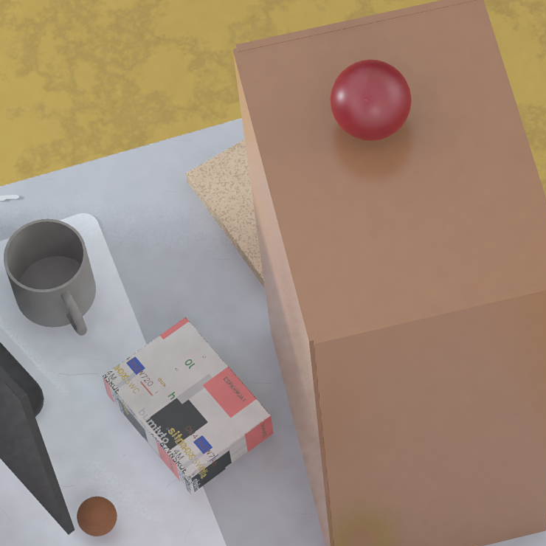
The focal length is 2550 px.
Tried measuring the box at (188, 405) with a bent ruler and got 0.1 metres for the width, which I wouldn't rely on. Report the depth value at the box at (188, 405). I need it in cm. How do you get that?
True span ≈ 15.0 cm
Edges: (141, 348), (235, 460)
Span in the image = √((235 − 141)² + (460 − 348)²) = 146 px
Distance from the camera = focal length × true span ÷ span in the image = 2550 × 15.0 ÷ 146 = 262.0 cm
